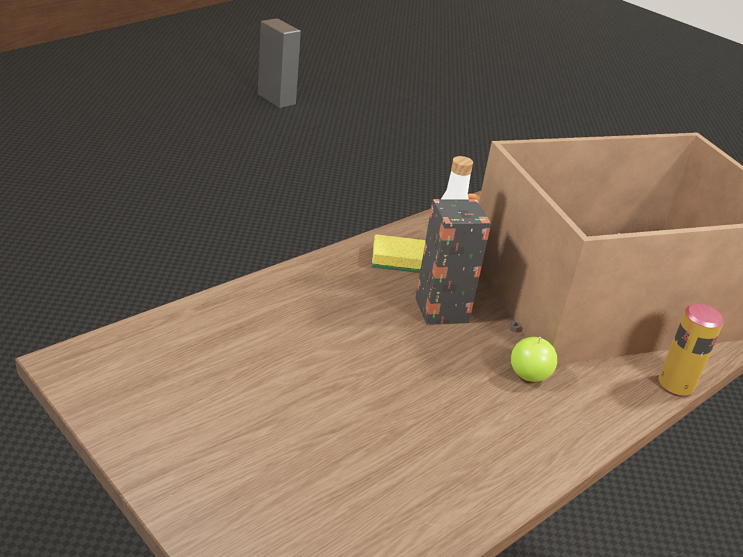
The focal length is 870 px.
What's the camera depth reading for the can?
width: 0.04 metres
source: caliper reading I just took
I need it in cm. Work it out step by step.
Physical size = 4.0 cm, as given
Opposite edges: (672, 342), (708, 357)
Apparent size = sqrt((708 - 672)**2 + (357 - 342)**2) = 39 px
Depth = focal length * physical size / apparent size = 870 * 4.0 / 39 = 89.2 cm
